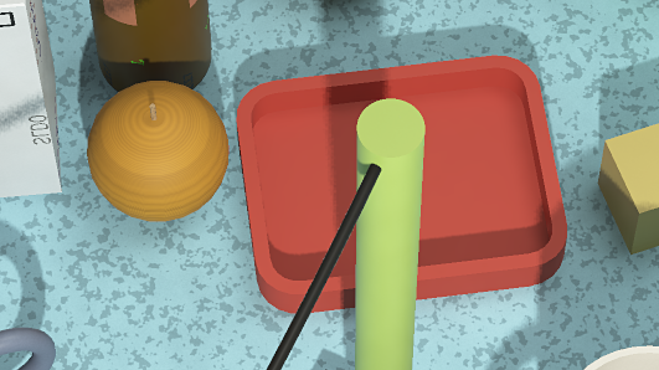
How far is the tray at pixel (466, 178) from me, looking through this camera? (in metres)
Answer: Its depth is about 1.221 meters.
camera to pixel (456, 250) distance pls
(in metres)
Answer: Somewhere near 1.203 meters.
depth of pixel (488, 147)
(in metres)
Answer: Estimated at 1.229 meters.
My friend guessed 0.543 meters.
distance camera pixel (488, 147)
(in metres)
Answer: Looks like 1.229 meters.
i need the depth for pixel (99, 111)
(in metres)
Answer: I'd say 1.194 meters.
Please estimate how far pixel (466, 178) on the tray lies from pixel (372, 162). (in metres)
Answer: roughly 0.333 meters
